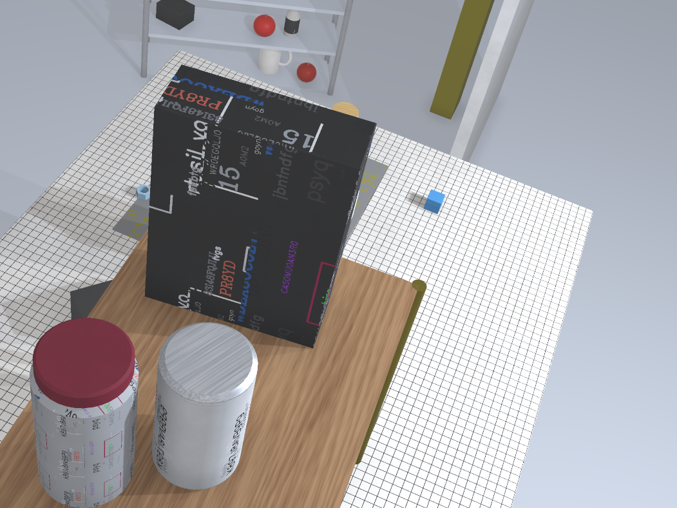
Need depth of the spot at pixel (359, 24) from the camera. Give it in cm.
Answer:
Around 336.4cm.
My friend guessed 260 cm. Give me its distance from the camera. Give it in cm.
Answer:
Around 336.4cm.
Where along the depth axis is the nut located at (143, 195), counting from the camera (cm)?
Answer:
Around 131.6cm.
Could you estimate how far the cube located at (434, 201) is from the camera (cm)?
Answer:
Around 139.8cm.
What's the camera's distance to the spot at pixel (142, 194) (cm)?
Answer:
Around 131.6cm.
